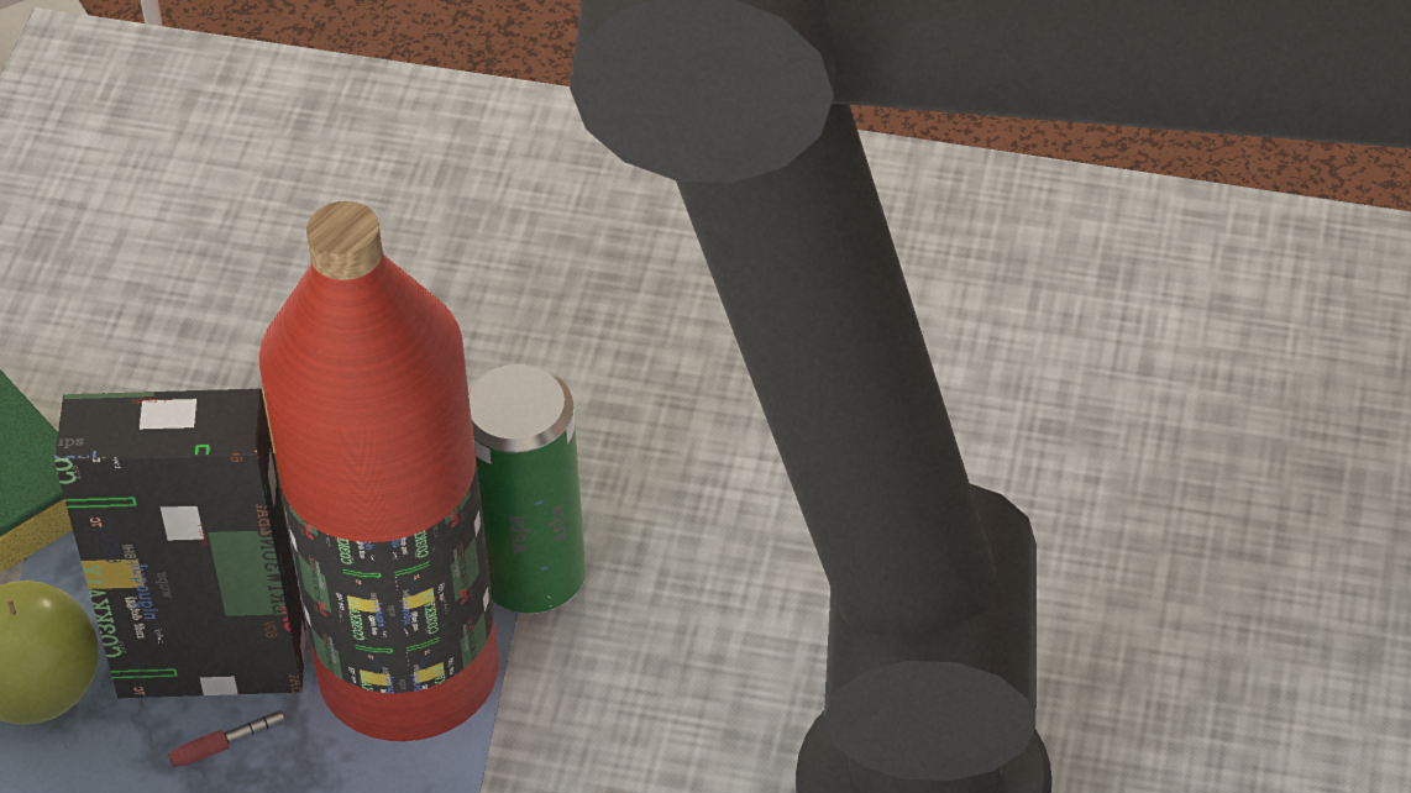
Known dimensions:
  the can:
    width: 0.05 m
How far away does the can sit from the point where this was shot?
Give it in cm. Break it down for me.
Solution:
Actual size ≈ 5.0 cm, as given
Opposite edges: (481, 494), (578, 483)
Apparent size = √((578 − 481)² + (494 − 483)²) = 98 px
Focal length ≈ 3350 px
Depth = focal length × actual size / apparent size = 3350 × 5.0 / 98 = 170.9 cm
